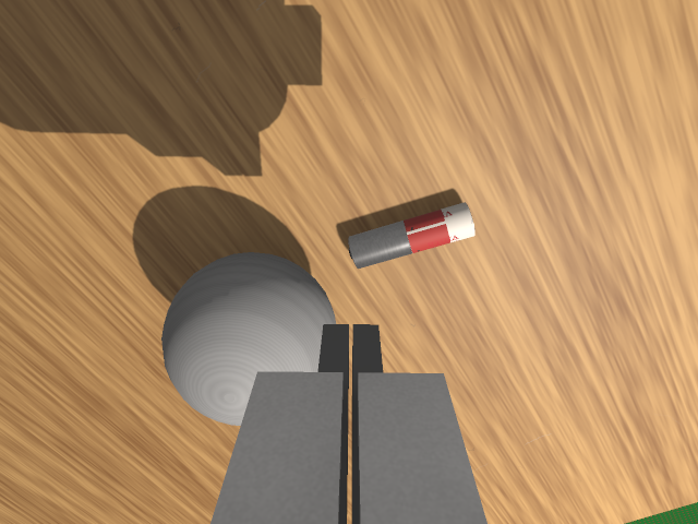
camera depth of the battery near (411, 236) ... 168 mm
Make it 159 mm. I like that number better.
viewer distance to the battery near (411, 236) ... 168 mm
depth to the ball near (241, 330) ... 136 mm
